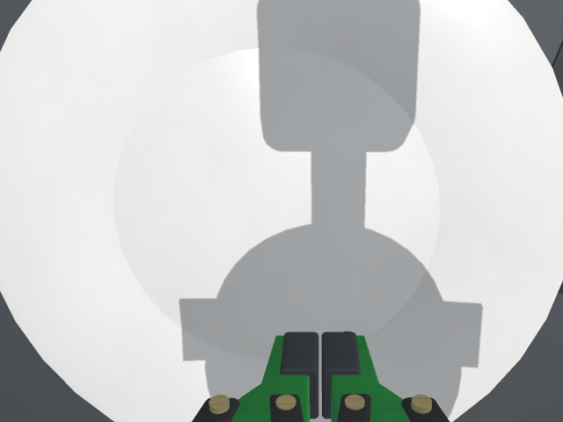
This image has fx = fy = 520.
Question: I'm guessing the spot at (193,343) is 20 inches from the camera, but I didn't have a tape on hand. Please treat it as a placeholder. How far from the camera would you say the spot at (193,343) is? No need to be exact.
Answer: About 10 inches

